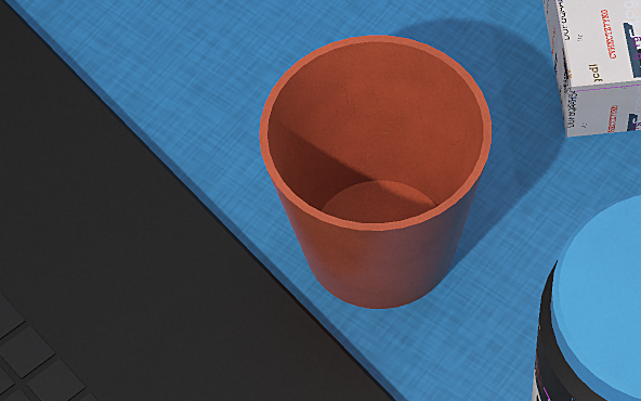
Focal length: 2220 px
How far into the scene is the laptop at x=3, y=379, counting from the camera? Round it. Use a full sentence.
The distance between the lens and the laptop at x=3, y=379 is 84 cm.
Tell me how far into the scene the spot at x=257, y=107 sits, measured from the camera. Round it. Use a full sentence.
The spot at x=257, y=107 sits 91 cm from the camera.
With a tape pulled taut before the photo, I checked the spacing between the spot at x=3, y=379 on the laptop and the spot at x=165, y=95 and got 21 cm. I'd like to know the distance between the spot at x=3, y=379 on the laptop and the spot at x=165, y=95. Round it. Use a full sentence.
The Euclidean distance from the spot at x=3, y=379 on the laptop to the spot at x=165, y=95 measures 21 cm.
